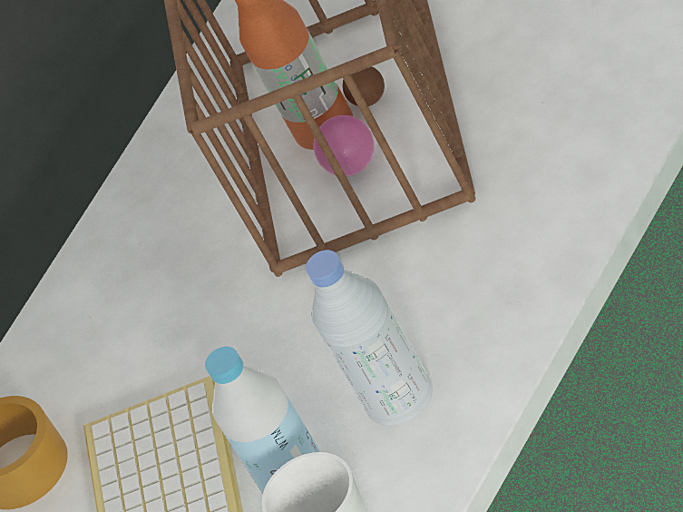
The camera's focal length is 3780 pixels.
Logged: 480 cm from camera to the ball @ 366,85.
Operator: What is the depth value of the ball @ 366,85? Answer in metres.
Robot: 4.8
